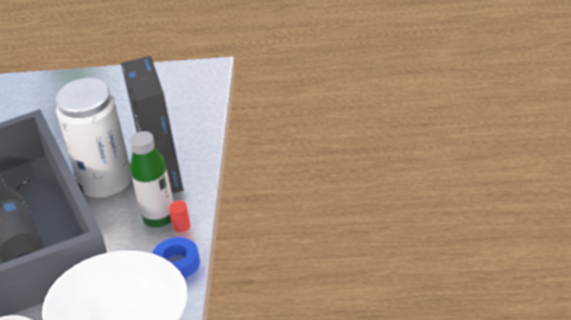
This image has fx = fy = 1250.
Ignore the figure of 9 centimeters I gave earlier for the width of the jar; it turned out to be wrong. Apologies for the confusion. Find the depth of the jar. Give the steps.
Physical span ≈ 7.4 cm
Edge pixels: (66, 144), (121, 131)
Span in the image = √((121 − 66)² + (144 − 131)²) = 57 px
Depth = focal length × physical span ÷ span in the image = 1250 × 7.4 ÷ 57 = 162.3 cm
